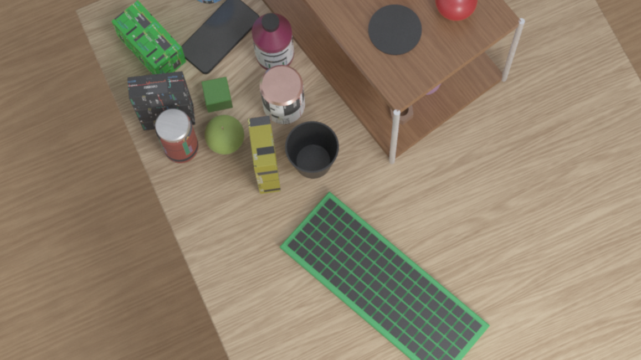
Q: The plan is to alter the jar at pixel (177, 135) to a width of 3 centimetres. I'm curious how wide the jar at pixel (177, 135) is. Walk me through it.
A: Depth: about 236.5 cm
Endpoints: (160, 142), (193, 129)
Apparent span = sqrt((193 - 160)^2 + (142 - 129)^2) = 35 px
Focal length: about 1410 px
Actual span = depth * apparent span / focal length = 236.5 * 35 / 1410 = 5.9 cm
